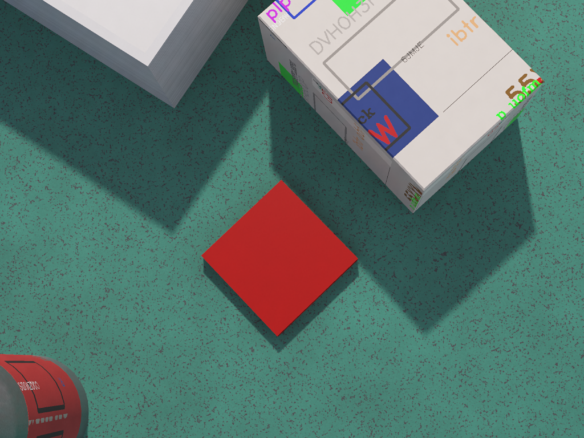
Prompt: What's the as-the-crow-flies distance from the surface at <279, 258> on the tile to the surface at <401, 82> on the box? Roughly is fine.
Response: 0.12 m

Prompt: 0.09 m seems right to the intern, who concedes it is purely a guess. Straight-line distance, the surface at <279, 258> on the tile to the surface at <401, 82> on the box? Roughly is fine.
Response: 0.12 m

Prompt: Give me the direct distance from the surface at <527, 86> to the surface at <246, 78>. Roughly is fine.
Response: 0.16 m

